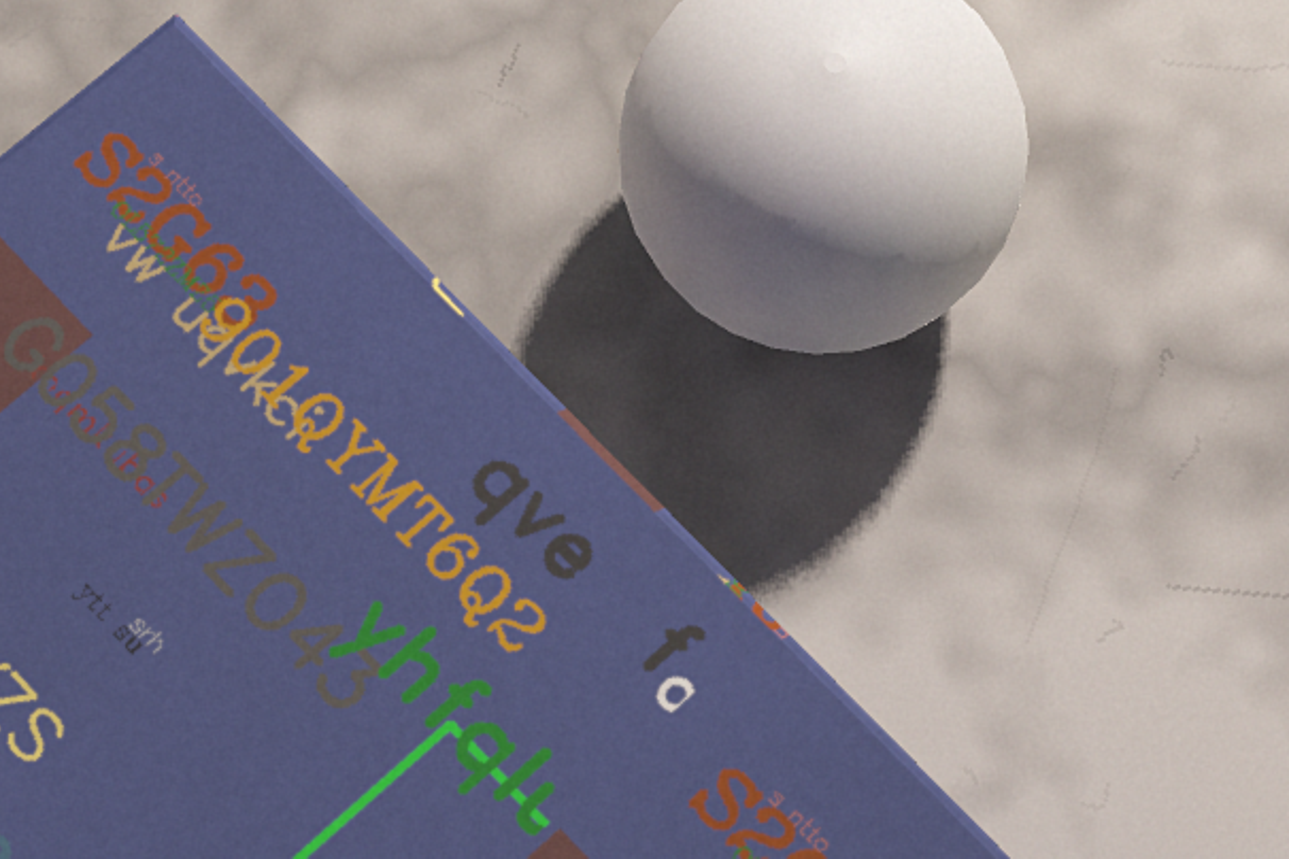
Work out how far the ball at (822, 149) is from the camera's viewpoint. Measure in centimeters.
about 42.5 centimetres
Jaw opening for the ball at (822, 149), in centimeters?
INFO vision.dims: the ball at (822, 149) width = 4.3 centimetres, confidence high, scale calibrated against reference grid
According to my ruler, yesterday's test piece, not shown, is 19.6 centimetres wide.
4.3 centimetres
